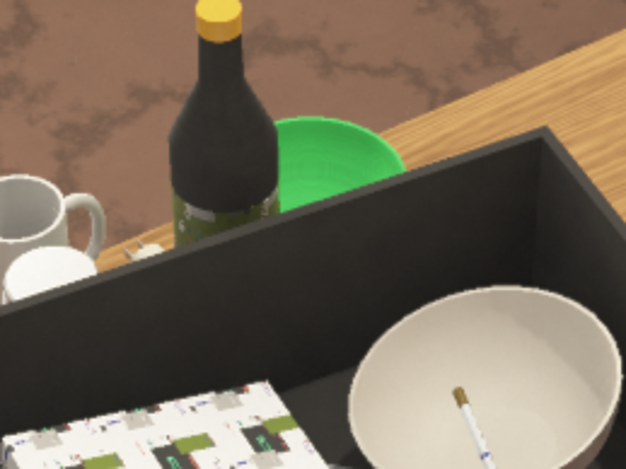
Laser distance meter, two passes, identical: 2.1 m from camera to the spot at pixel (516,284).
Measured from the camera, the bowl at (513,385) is 2 m away.
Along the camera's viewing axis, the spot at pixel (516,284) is 2.1 m out.
